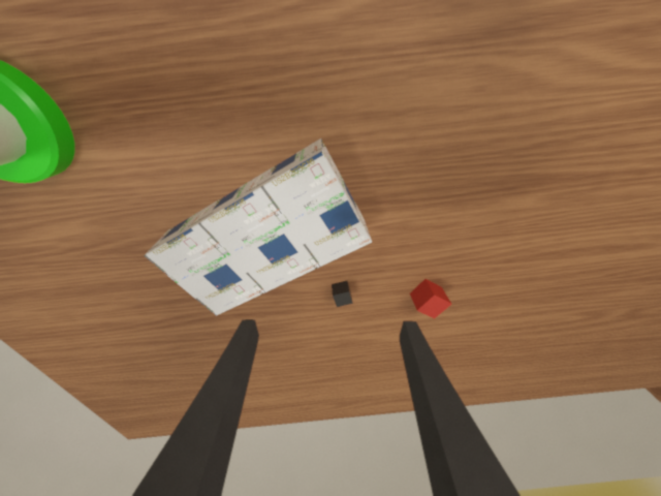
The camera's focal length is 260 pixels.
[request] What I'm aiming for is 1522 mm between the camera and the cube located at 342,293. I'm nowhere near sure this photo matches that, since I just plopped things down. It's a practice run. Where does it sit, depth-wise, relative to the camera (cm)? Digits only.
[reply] 30.2
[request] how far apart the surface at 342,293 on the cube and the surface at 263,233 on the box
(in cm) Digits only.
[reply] 12.8
